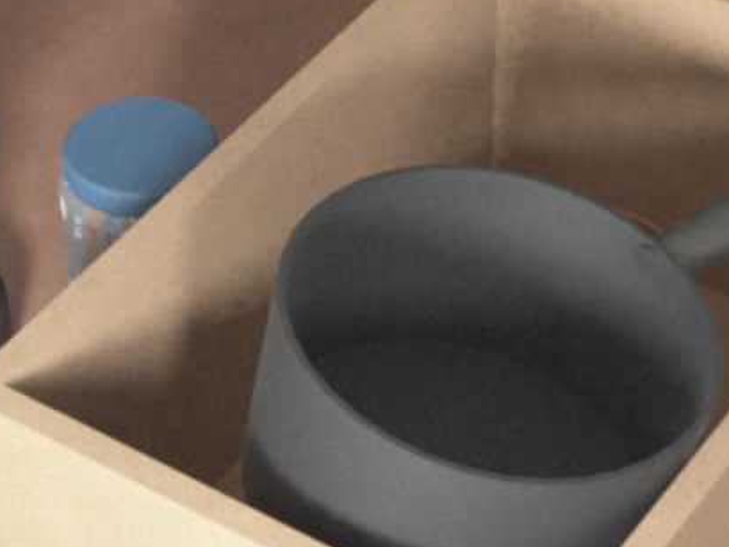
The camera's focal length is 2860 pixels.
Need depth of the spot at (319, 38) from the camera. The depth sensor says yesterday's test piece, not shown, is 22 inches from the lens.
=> 59.1 inches
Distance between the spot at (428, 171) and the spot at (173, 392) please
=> 6.3 inches
